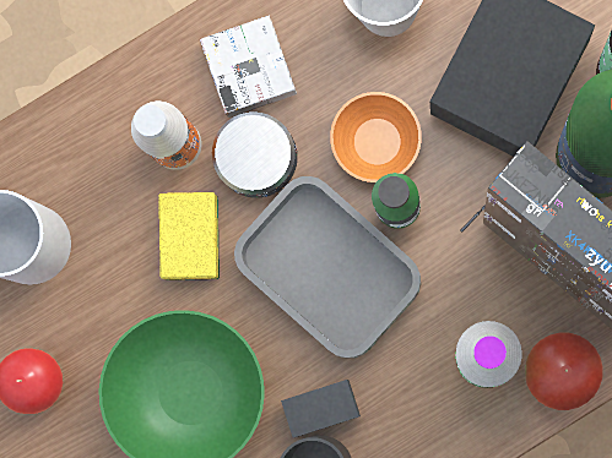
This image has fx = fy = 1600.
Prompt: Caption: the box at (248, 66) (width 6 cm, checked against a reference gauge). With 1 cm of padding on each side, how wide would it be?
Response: 8 cm

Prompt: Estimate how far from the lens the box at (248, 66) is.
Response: ~133 cm

